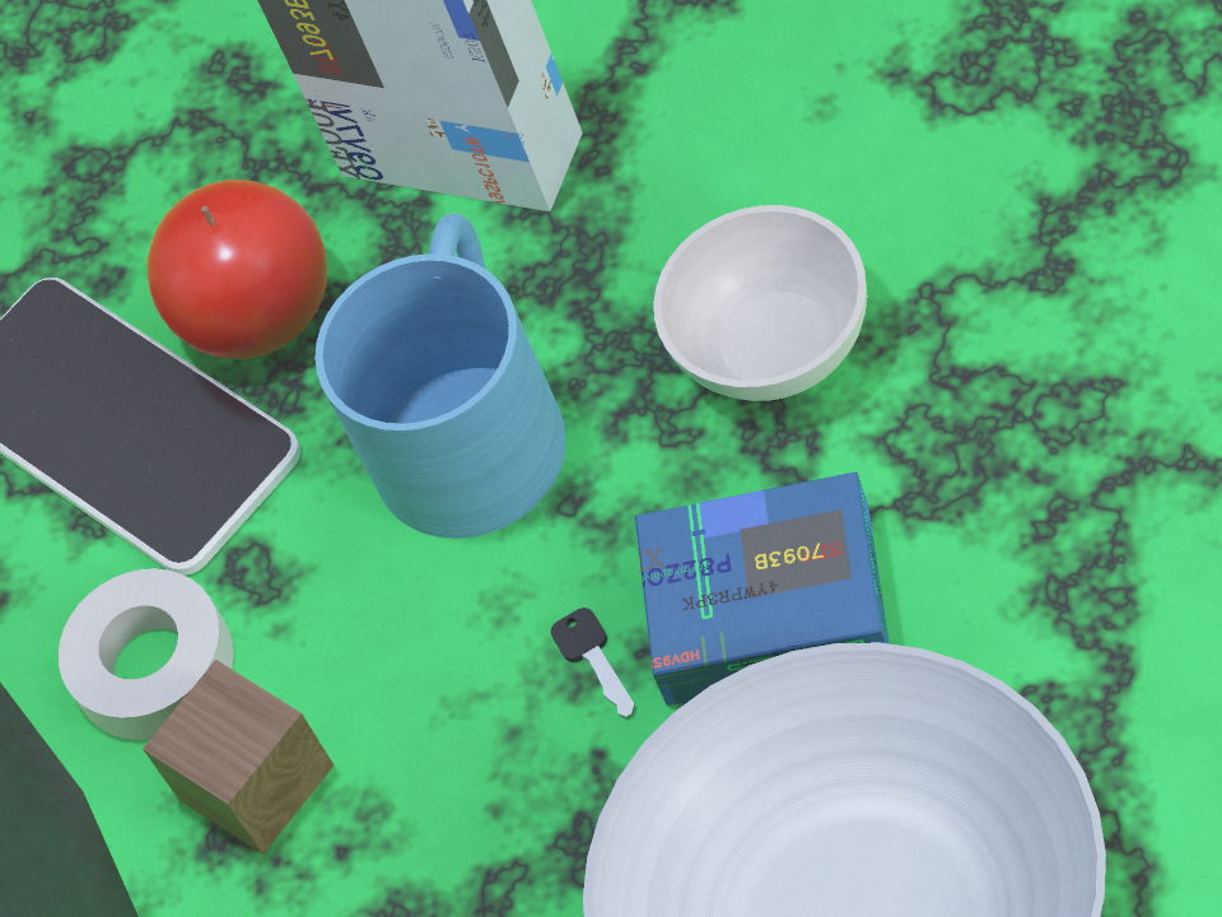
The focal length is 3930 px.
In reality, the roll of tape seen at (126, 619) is 0.06 m wide.
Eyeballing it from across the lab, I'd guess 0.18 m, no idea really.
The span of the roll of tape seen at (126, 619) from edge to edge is 0.06 m.
